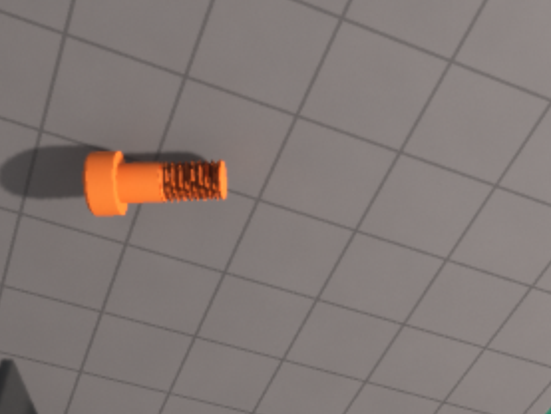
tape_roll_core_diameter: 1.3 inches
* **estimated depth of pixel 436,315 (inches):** 12.8
